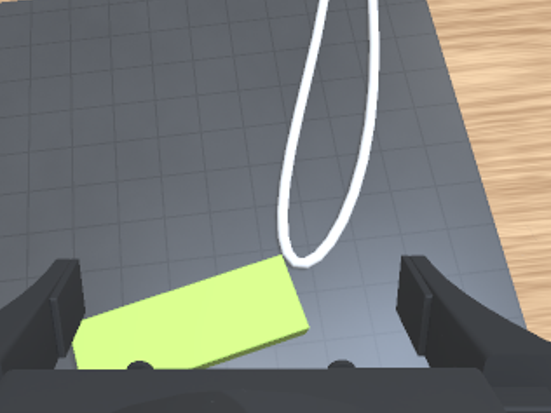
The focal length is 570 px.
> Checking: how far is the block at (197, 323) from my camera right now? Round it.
It's about 27 cm away.
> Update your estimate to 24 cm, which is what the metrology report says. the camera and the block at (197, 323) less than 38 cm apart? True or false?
true
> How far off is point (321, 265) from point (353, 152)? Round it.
Straight line: 6 cm.
